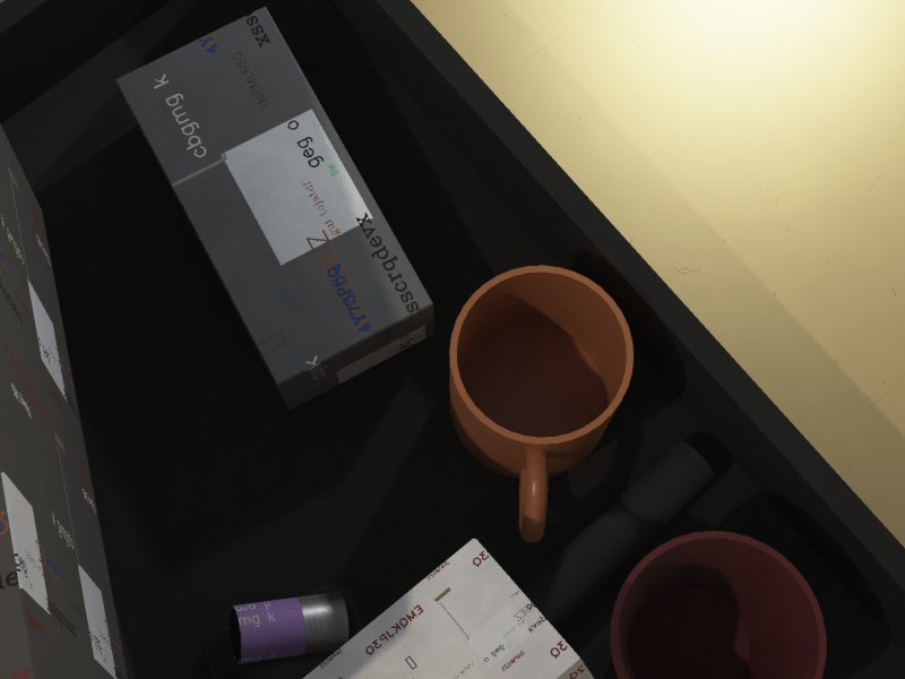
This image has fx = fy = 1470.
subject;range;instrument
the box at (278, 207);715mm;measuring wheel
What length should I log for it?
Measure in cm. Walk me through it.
Distance ≈ 71.5 cm, as given
Edges: (193, 41), (366, 368)
Span in pixels = sqrt((366 - 193)^2 + (368 - 41)^2) = 370 px
Actual span = distance * span in pixels / focal length = 71.5 * 370 / 1470 = 18.0 cm
